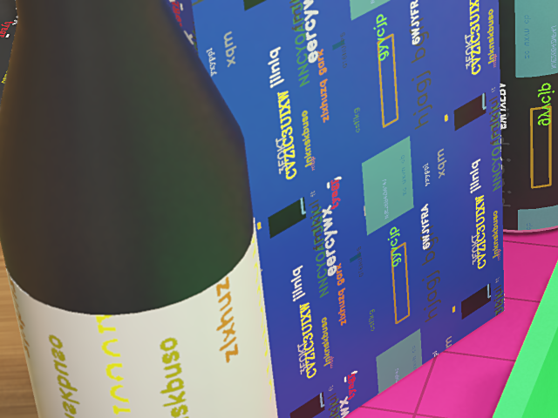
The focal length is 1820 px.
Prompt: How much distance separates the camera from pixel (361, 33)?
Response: 48 centimeters

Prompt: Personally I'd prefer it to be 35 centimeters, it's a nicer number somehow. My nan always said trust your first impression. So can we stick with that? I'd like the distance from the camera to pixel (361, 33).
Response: 48 centimeters

